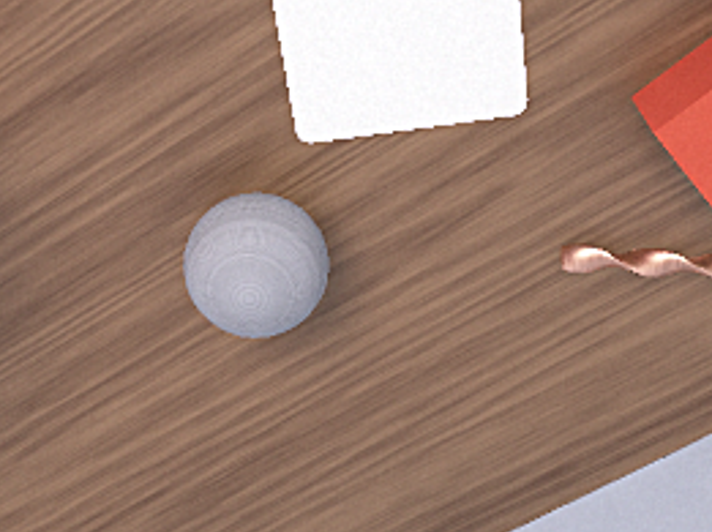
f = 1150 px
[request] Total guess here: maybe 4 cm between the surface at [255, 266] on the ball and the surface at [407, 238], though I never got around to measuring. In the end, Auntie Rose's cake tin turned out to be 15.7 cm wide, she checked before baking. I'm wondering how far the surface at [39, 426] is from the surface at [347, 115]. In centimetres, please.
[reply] 12.2 cm.
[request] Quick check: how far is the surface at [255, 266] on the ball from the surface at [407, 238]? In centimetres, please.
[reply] 4.8 cm.
